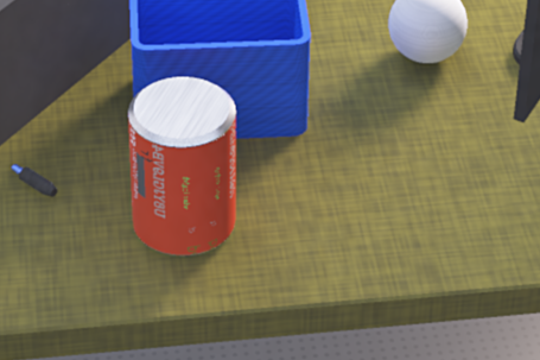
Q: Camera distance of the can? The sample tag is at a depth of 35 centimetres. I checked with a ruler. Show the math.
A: True span ≈ 7.1 cm
Edge pixels: (131, 166), (234, 166)
Apparent span = 234 - 131 = 103 px
Focal length ≈ 1920 px
Distance = focal length × true span / apparent span = 1920 × 7.1 / 103 = 132.3 cm
